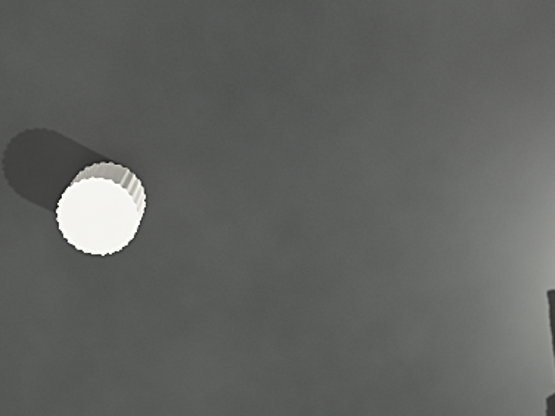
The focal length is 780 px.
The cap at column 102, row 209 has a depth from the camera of 310 mm.
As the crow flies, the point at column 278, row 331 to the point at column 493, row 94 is 141 mm.
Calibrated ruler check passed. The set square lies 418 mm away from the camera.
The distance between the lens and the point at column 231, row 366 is 363 mm.
